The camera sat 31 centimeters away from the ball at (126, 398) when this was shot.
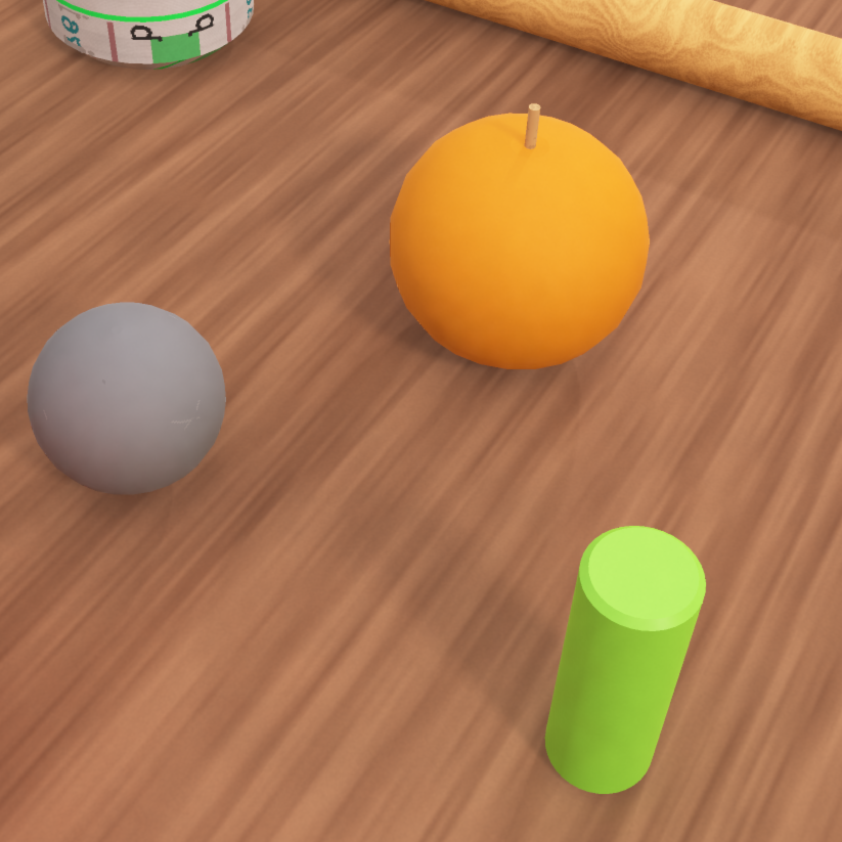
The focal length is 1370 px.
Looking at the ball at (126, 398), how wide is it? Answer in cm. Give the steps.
Distance from the camera ≈ 31.0 cm (as stated)
Edges: (57, 468), (195, 330)
Size in the image = √((195 − 57)² + (468 − 330)²) = 195 px
Physical size = distance from the camera × size in the image ÷ focal length = 31.0 × 195 ÷ 1370 = 4.4 cm
